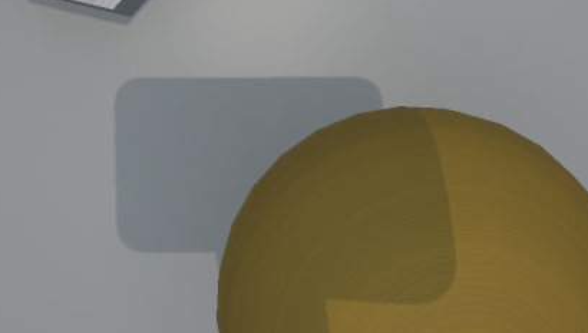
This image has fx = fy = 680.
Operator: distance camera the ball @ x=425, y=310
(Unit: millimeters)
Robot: 92 mm.
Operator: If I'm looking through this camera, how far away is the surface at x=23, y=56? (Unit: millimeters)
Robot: 151 mm.
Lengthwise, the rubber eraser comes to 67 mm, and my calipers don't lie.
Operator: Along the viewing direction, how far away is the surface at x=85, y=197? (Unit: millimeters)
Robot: 156 mm.
